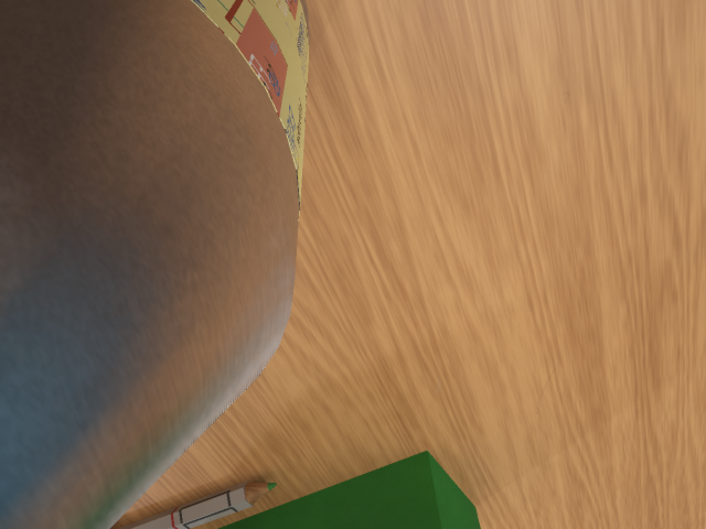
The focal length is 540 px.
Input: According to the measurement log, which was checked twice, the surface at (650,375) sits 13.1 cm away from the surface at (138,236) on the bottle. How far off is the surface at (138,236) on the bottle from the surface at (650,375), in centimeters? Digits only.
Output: 13.1
